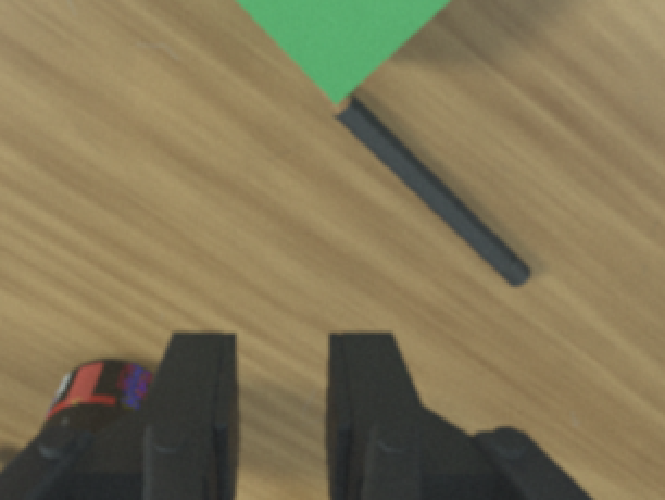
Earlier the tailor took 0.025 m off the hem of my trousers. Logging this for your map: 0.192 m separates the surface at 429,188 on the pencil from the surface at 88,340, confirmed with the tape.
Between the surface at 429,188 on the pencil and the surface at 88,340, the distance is 0.192 m.
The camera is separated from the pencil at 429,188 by 0.314 m.
